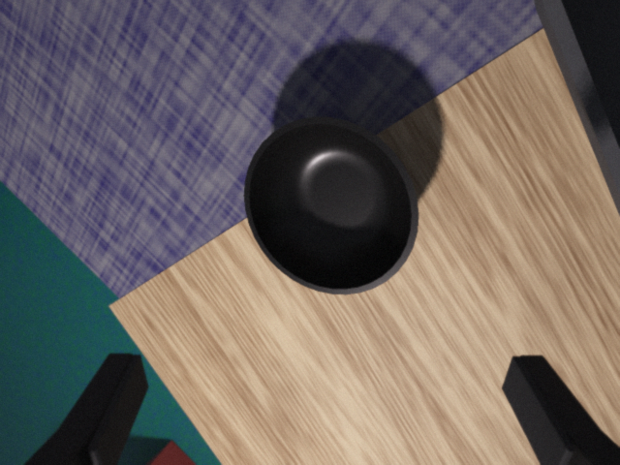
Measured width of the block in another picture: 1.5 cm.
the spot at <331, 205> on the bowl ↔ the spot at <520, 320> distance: 11 cm
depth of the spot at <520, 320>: 20 cm
